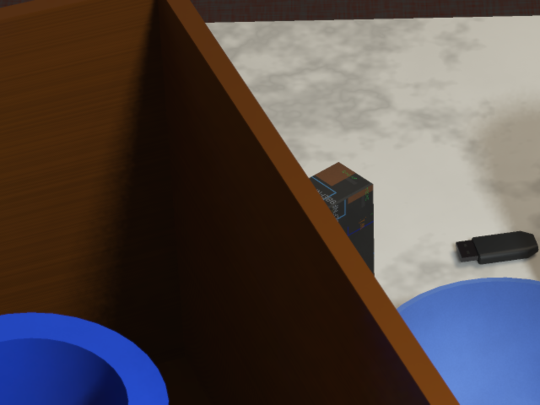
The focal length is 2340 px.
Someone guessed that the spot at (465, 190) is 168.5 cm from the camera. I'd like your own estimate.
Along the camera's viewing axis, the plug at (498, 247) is 122.1 cm out.
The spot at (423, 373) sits 82.2 cm from the camera.
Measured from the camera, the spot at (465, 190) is 127.3 cm away.
